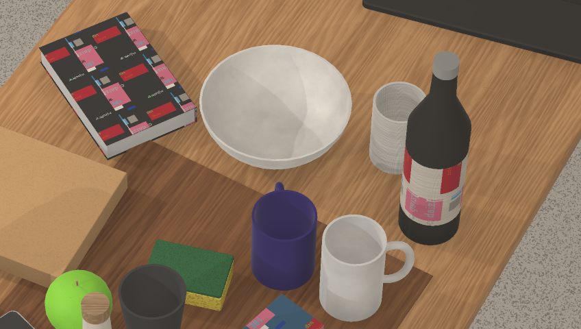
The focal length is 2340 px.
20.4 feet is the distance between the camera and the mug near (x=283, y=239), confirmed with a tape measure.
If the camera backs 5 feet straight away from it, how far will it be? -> 25.4 feet
